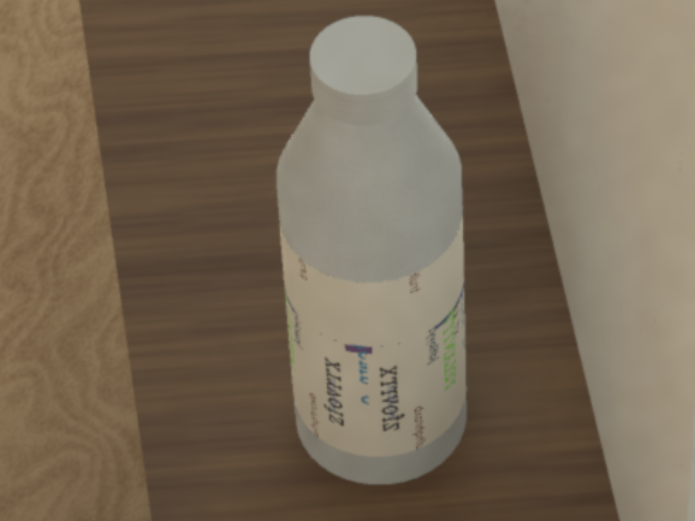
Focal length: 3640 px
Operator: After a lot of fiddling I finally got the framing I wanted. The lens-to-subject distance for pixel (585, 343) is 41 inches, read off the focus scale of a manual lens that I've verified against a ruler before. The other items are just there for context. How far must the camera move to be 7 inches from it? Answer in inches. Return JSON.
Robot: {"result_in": 34}
